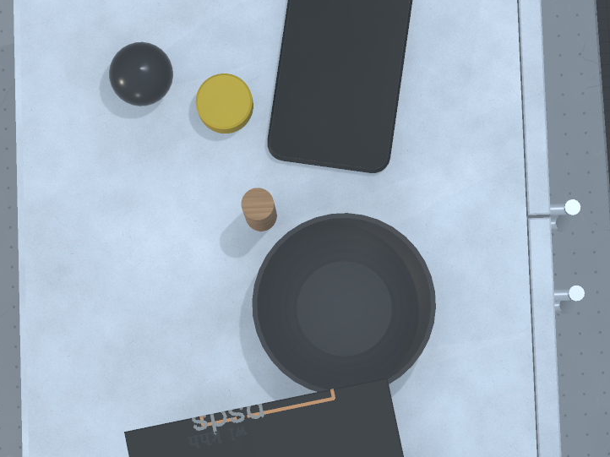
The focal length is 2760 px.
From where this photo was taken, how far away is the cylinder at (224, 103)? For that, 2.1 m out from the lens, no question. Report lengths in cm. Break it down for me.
Distance ~ 210.0 cm (from the question)
Answer: 210.0 cm
